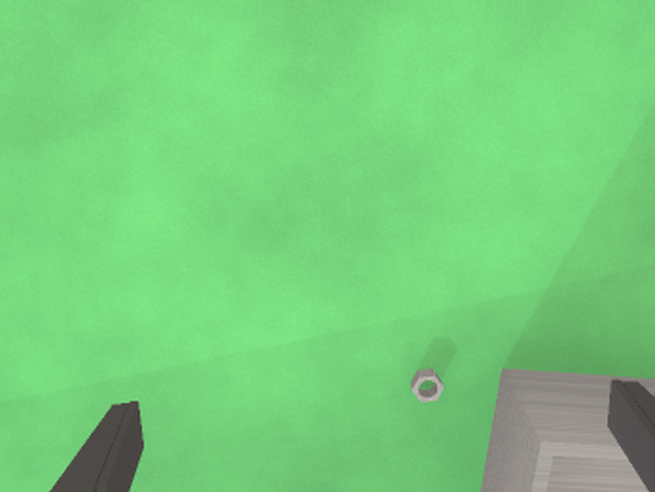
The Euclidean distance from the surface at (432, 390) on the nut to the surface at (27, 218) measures 14.9 centimeters.
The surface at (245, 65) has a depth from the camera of 22.5 centimeters.
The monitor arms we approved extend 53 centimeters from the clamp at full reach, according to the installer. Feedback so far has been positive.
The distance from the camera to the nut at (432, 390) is 26.4 centimeters.
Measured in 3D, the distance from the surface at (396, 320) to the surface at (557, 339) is 5.7 centimeters.
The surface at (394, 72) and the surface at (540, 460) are 12.5 centimeters apart.
